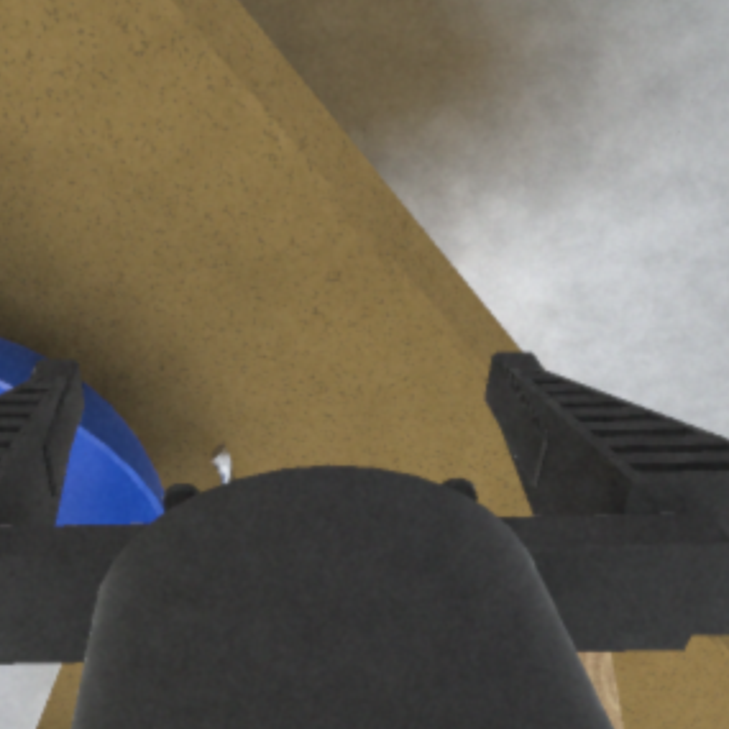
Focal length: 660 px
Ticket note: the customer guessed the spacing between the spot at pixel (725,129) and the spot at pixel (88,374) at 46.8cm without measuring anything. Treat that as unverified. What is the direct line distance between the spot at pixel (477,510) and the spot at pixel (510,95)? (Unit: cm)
A string stretched from the spot at pixel (477,510) to the spot at pixel (510,95) would measure 76.7cm.
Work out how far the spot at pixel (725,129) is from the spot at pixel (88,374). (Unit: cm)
Going straight from the spot at pixel (725,129) to the spot at pixel (88,374) covers 78.7cm.
